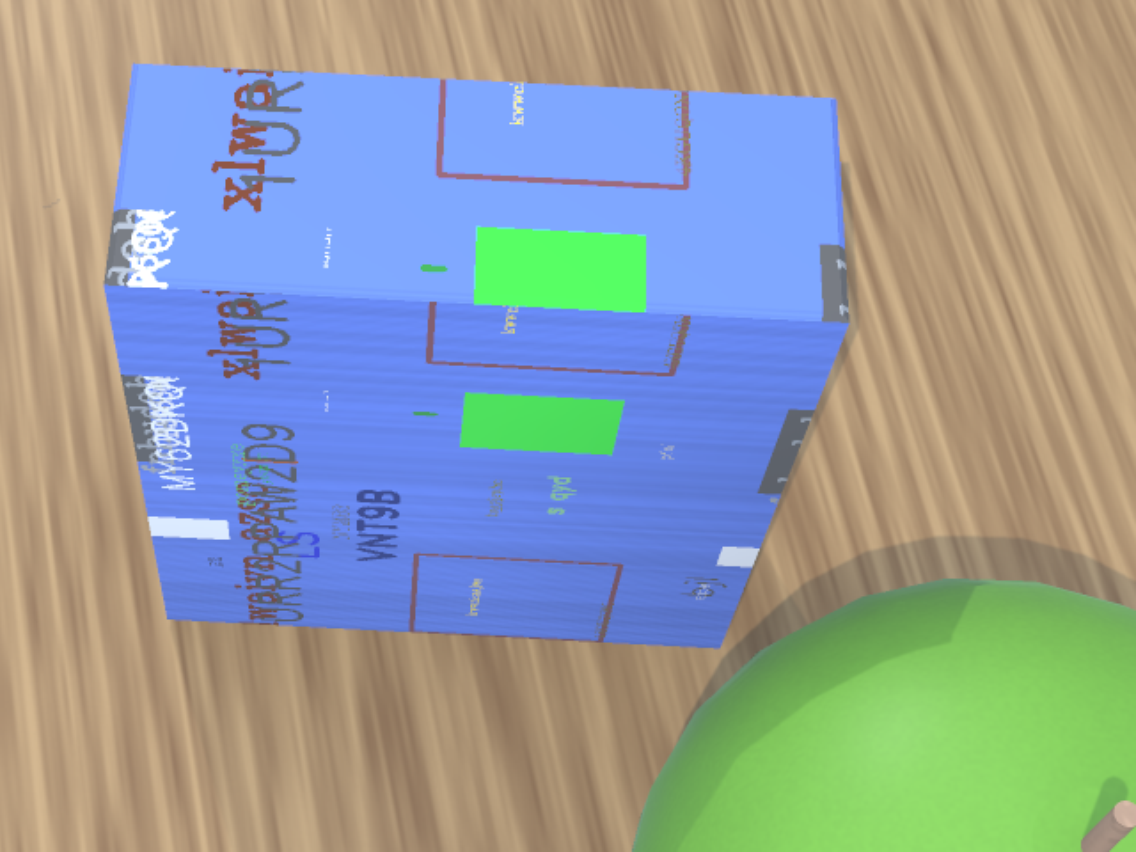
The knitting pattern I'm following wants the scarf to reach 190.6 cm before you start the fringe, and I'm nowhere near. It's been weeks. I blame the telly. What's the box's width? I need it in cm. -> 7.6 cm
